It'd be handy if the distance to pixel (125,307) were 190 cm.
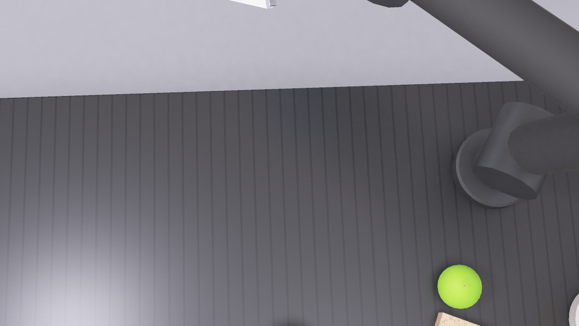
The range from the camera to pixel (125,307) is 115.1 cm.
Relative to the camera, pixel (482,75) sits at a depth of 213.6 cm.
